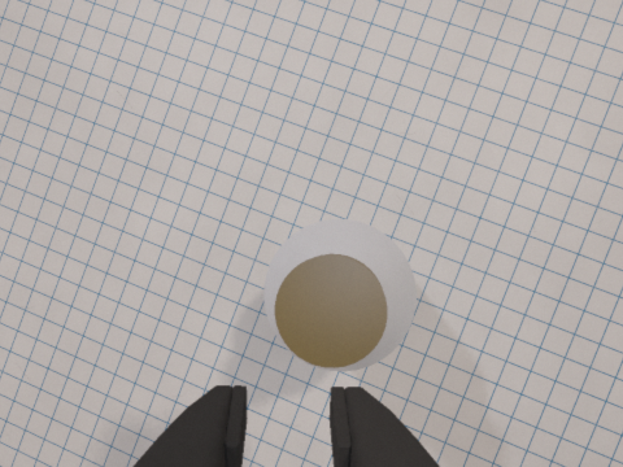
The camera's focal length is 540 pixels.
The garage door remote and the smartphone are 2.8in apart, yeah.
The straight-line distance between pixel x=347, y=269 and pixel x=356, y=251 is 1in.
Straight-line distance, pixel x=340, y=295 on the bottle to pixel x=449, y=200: 6.2in.
